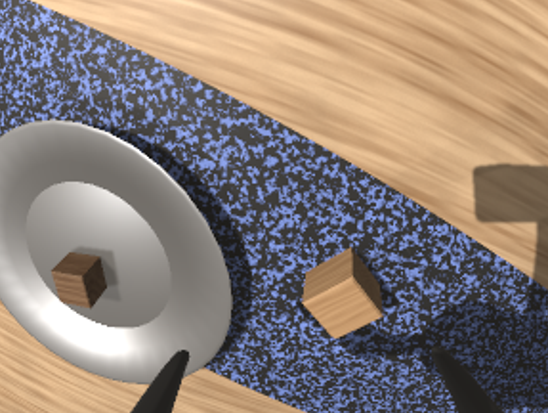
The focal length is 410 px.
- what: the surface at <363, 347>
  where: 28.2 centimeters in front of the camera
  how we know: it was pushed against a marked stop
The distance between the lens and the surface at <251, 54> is 20.7 centimeters.
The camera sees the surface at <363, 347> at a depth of 28.2 centimeters.
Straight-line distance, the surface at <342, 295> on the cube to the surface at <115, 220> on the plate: 15.5 centimeters.
